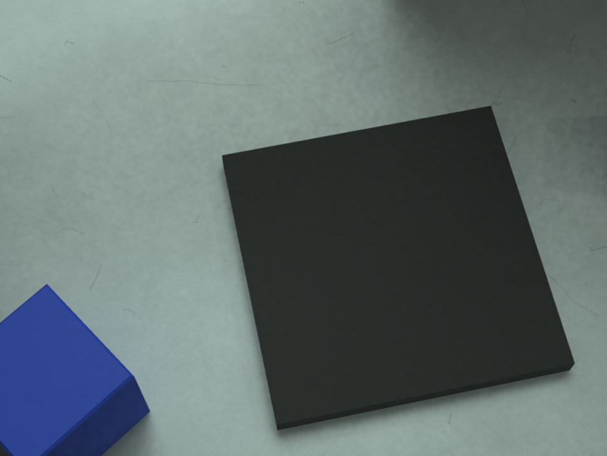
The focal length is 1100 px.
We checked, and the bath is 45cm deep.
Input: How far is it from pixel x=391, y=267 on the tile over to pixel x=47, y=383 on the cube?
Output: ~12.2cm.
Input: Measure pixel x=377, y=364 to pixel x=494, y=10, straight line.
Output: ~15.4cm.
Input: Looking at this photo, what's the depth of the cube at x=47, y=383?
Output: ~32.5cm.
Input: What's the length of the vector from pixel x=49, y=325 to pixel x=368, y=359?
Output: ~10.4cm.
